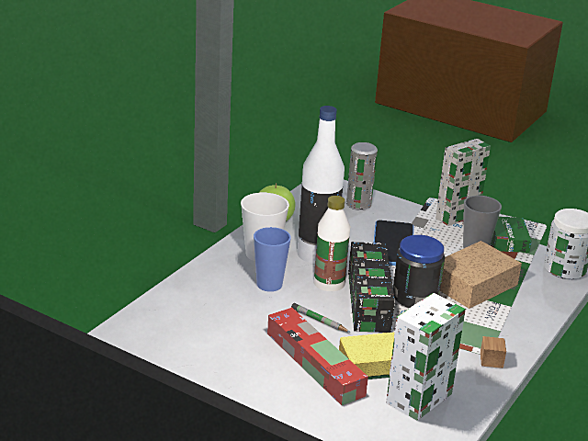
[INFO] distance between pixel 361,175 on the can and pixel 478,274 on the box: 0.36 m
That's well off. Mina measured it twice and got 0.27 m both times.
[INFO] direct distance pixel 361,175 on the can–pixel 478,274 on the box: 0.27 m
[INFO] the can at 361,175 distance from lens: 1.66 m
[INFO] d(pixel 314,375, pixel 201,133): 1.26 m
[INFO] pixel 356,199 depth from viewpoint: 1.68 m
